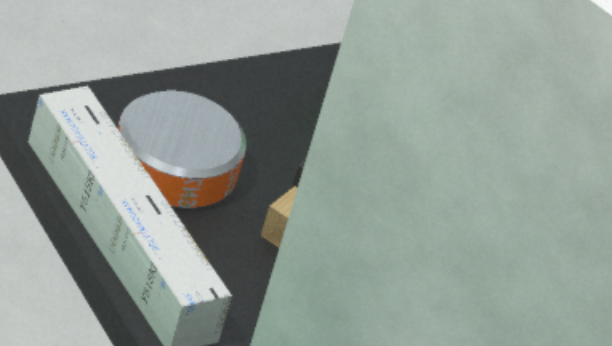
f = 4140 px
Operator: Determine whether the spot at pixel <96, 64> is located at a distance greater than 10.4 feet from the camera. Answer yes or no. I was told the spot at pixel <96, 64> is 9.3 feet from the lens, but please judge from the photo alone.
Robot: yes
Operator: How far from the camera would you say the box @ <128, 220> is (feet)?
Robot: 8.6
